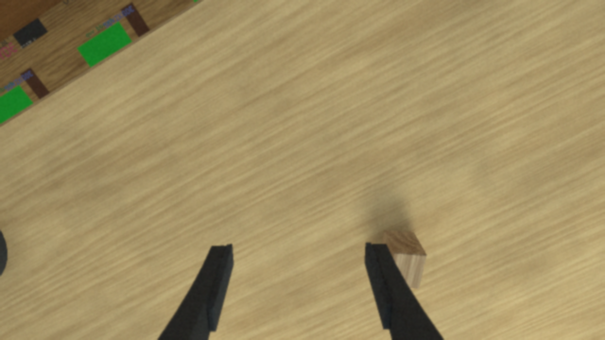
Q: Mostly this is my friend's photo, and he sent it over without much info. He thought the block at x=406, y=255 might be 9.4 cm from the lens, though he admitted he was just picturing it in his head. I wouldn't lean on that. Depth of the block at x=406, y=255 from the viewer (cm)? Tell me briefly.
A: I'd estimate 28.2 cm.
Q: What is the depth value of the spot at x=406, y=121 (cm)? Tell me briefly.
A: Maybe 28.5 cm.
